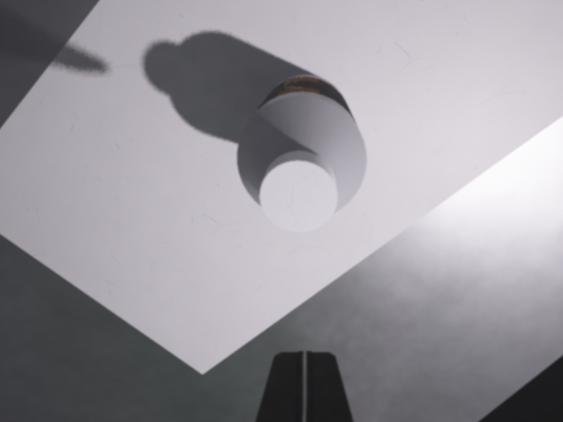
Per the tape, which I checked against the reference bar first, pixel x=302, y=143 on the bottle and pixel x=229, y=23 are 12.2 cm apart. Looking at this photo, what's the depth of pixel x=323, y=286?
~29.1 cm.
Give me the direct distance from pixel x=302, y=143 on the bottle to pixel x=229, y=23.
12.2 cm.
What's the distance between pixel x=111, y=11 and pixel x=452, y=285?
~29.3 cm.
